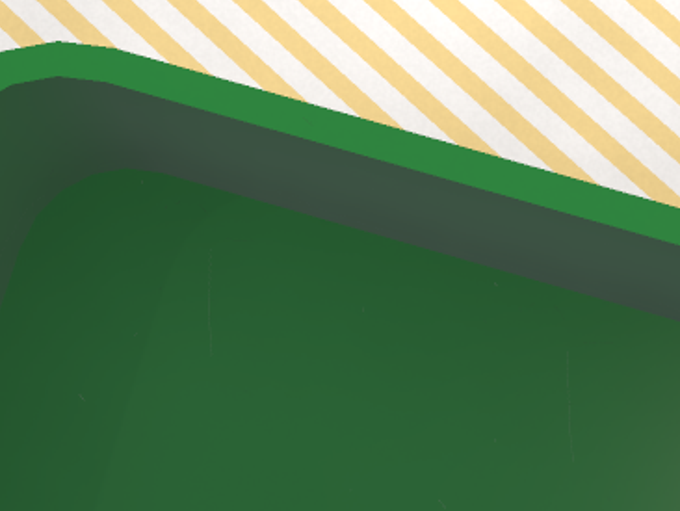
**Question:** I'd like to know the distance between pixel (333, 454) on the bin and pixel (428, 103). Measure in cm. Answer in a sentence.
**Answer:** Measured point to point, pixel (333, 454) on the bin and pixel (428, 103) are 6.5 cm apart.

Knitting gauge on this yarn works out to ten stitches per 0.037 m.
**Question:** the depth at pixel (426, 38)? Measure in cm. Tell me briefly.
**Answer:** Pixel (426, 38) sits 21.1 cm from the camera.

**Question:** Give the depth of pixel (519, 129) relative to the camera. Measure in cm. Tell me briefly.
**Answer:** Measured from the camera, pixel (519, 129) is 20.9 cm away.

